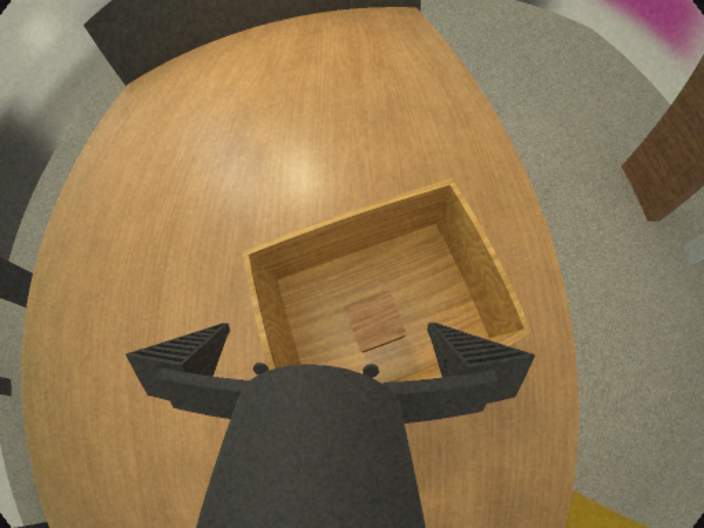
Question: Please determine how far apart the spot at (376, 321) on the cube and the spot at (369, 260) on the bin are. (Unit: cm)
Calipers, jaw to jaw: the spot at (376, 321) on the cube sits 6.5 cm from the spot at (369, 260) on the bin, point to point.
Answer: 6.5

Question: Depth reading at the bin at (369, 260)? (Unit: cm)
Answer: 22.5

